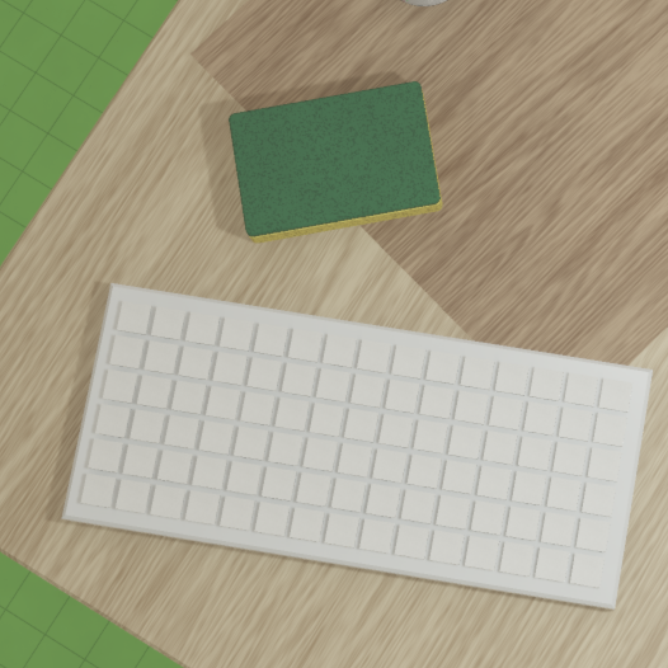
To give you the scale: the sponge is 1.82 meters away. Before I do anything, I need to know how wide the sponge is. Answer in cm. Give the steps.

Distance from the camera: about 182.0 cm (your figure)
Edges: (323, 98), (346, 226)
Size in pixels = sqrt((346 - 323)^2 + (226 - 98)^2) = 130 px
Focal length: about 2630 px
Actual size = distance from the camera * size in pixels / focal length = 182.0 * 130 / 2630 = 9.0 cm
